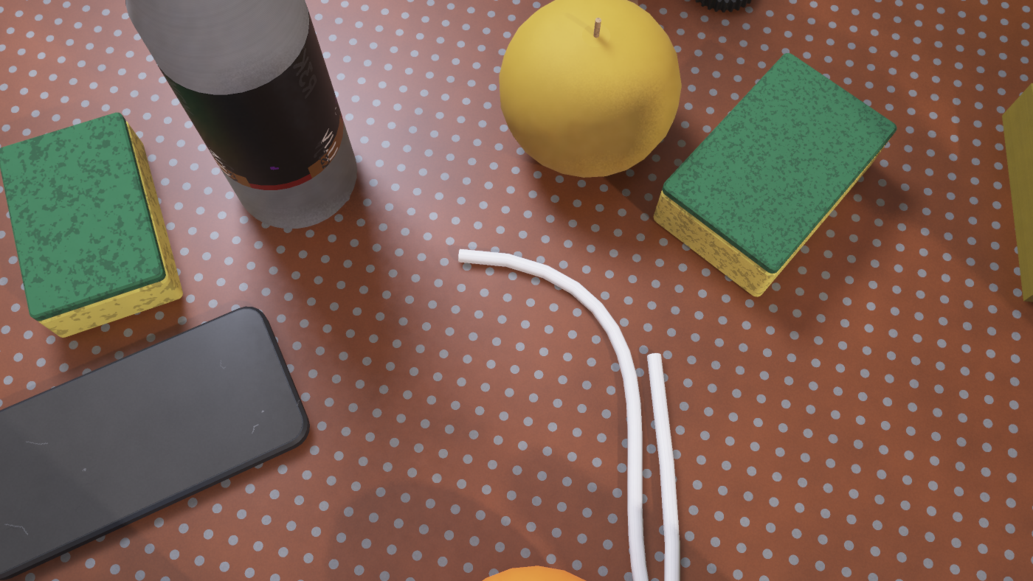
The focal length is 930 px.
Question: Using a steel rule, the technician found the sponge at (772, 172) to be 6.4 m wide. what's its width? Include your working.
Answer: 6.4 m can't be right, so I'll go by the picture.
Distance ≈ 41.8 cm
Opposite edges: (718, 124), (827, 216)
Size in the image = √((827 - 718)² + (216 - 124)²) = 143 px
Actual size = distance · size in the image / focal length = 41.8 · 143 / 930 = 6.4 cm
